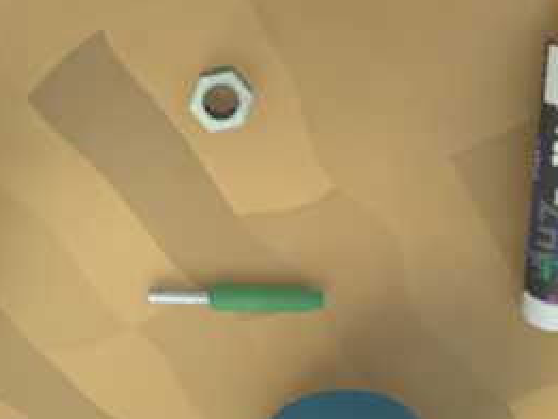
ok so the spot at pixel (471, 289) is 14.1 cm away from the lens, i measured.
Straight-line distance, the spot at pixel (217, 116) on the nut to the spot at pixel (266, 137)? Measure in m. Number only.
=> 0.012
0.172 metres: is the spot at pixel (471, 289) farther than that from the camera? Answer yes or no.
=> no
